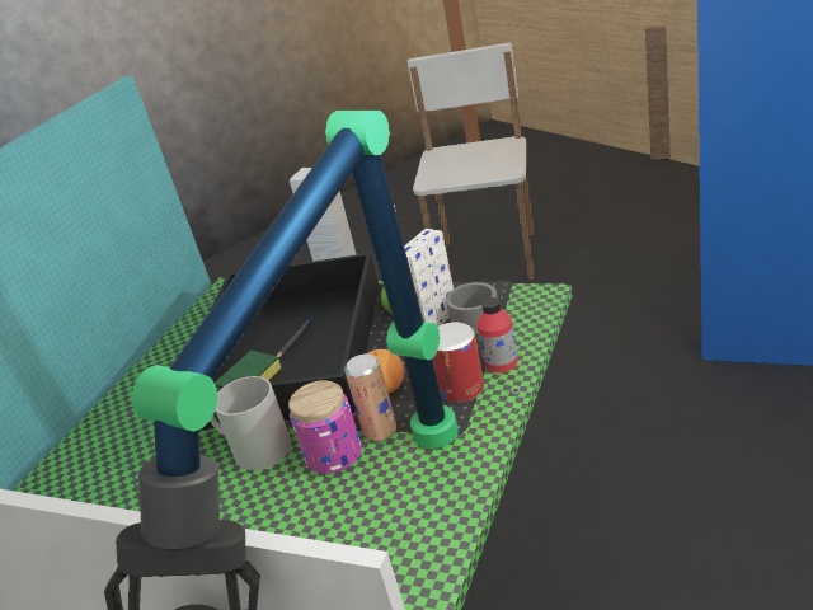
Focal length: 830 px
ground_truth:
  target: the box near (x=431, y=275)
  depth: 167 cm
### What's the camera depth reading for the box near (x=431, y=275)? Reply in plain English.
Seen from the camera, the box near (x=431, y=275) lies at a depth of 167 cm.

